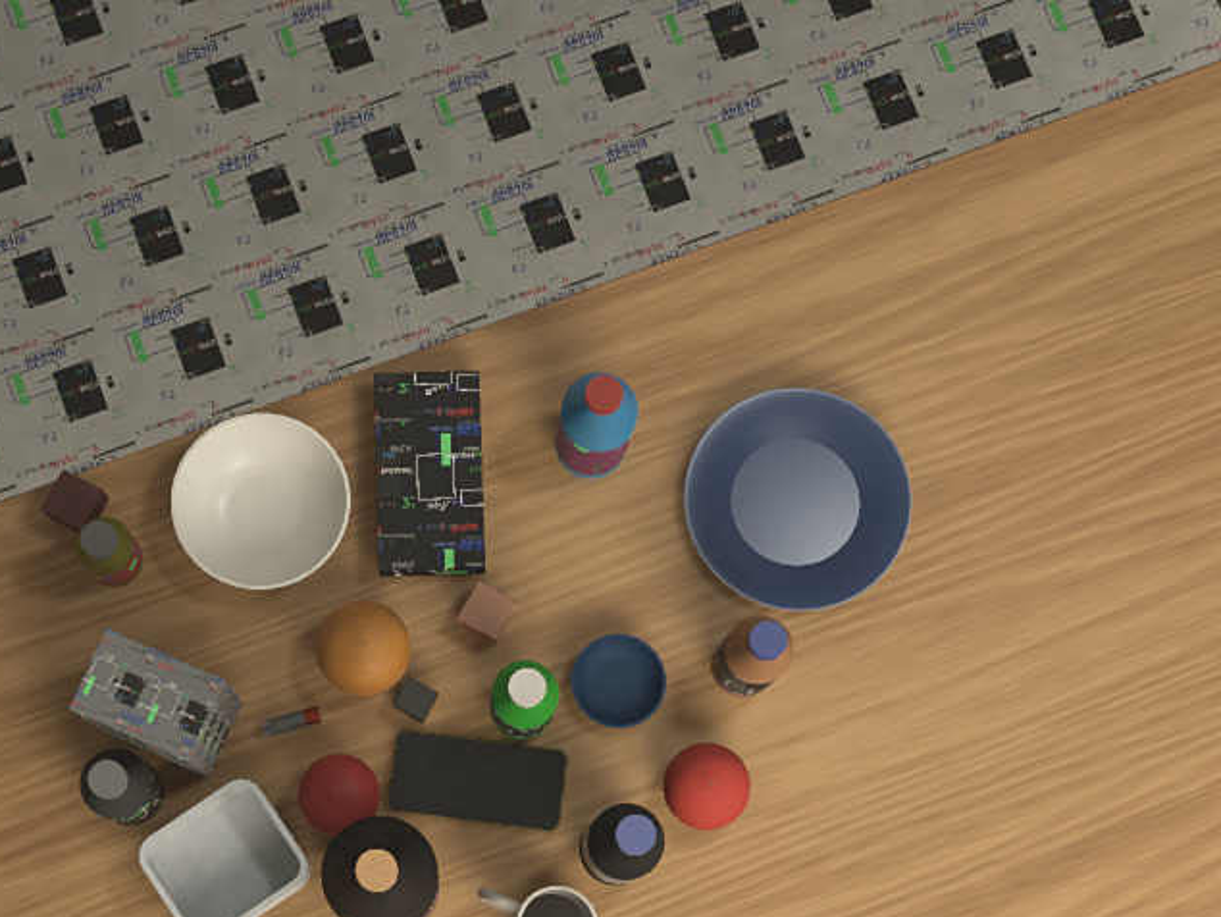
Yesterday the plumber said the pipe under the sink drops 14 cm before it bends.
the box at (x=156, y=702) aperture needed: 7 cm.
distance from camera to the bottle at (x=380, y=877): 171 cm.
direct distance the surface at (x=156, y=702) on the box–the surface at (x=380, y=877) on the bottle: 27 cm.
